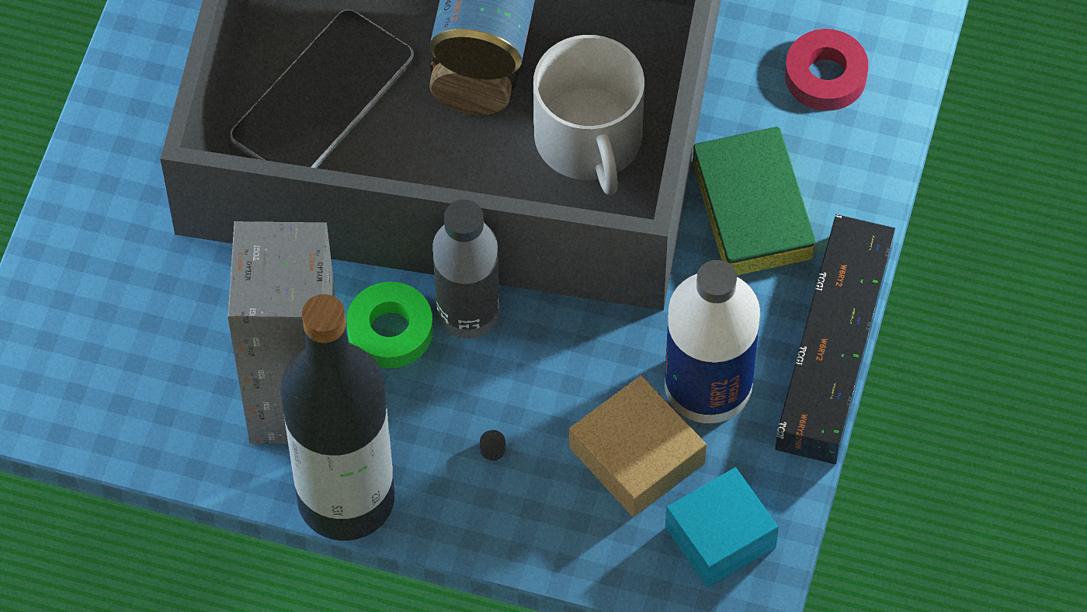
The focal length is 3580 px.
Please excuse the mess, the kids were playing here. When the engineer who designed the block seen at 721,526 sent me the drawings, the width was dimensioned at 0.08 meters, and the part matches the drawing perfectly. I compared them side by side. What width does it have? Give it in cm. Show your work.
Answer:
Real size: about 8.0 cm (given)
So the width is 8.0 cm.
